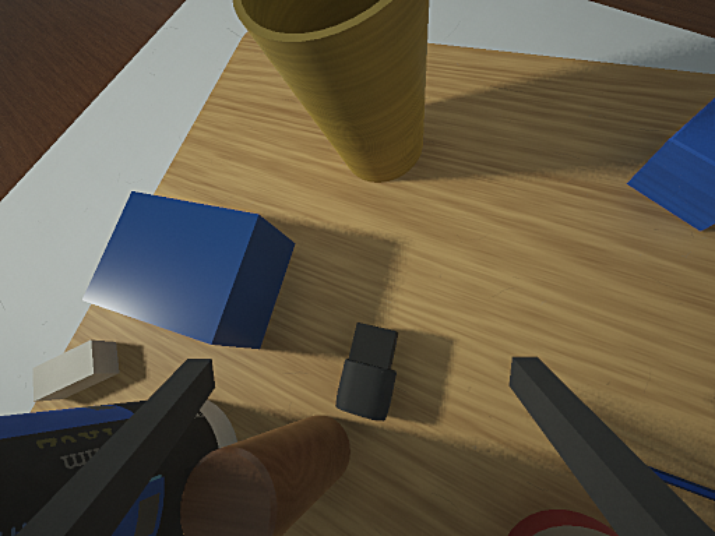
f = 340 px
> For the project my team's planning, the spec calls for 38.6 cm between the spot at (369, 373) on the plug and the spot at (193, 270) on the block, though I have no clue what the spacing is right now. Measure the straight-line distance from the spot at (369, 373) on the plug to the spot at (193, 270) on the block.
9.4 cm
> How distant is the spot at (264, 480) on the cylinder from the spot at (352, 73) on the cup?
12.5 cm
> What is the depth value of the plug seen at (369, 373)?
14.7 cm
